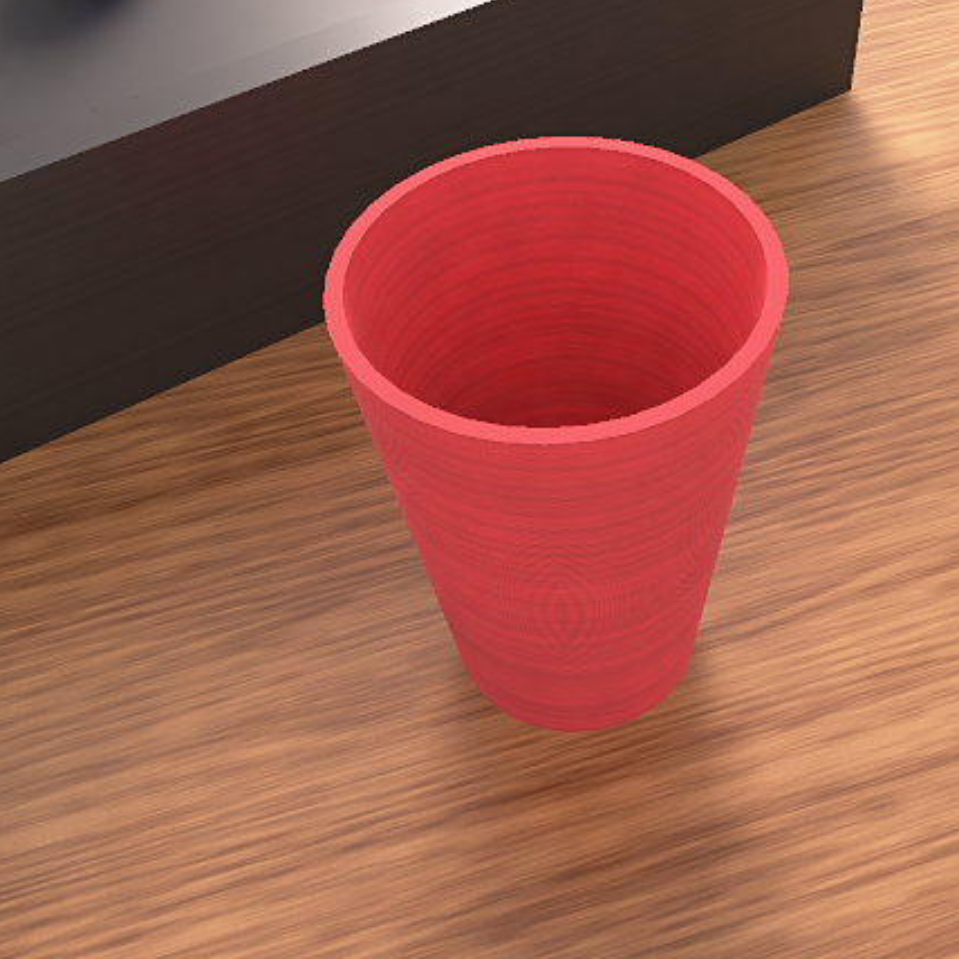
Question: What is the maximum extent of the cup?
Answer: 10.1 centimeters

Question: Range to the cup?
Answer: 25.2 centimeters

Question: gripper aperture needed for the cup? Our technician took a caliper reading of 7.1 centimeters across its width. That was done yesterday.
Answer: 7.1 centimeters

